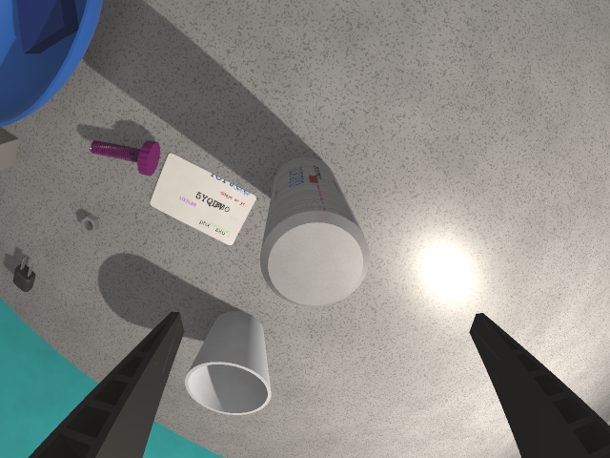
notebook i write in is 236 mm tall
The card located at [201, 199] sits 275 mm from the camera.
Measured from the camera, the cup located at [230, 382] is 302 mm away.
